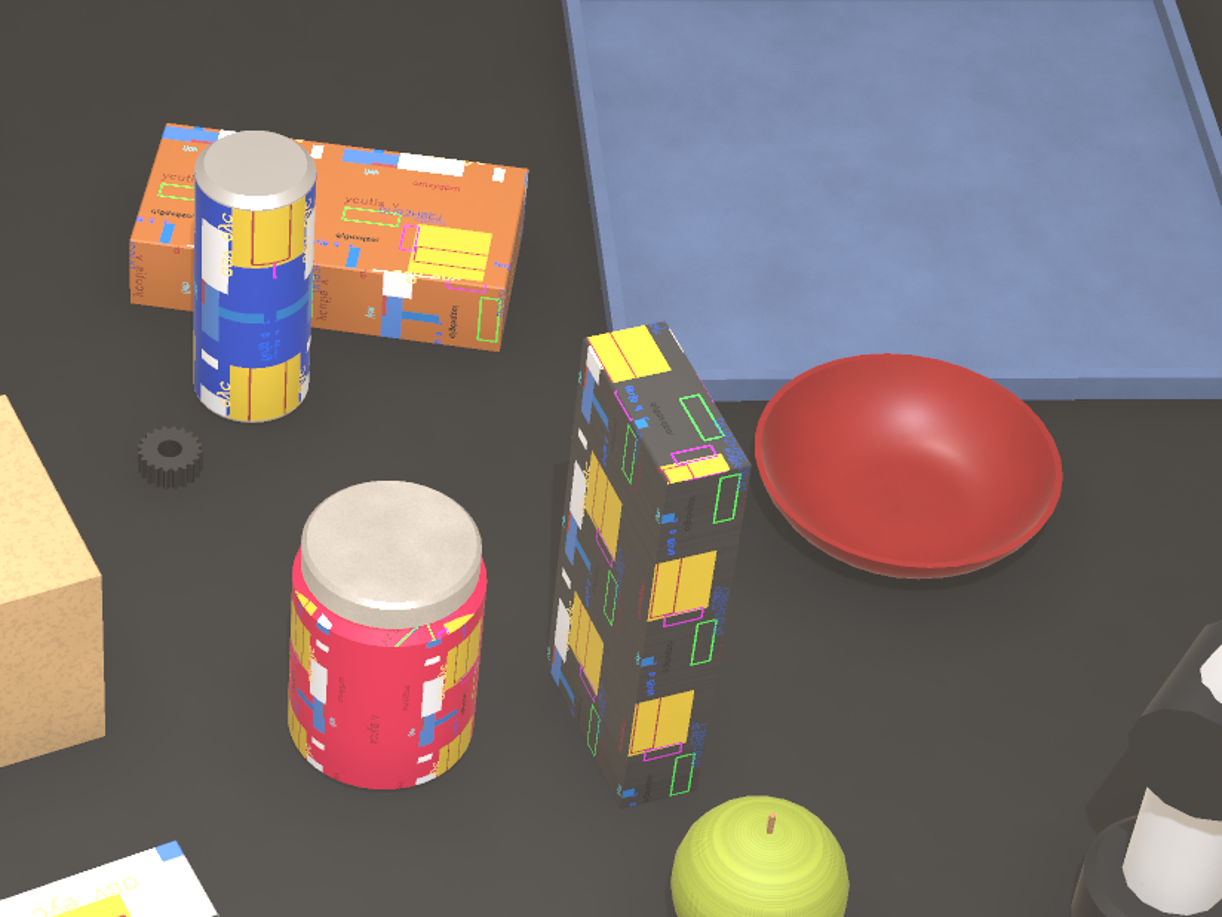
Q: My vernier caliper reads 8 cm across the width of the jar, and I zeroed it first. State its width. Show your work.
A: True size ≈ 8.0 cm (given)
Answer: 8.0 cm
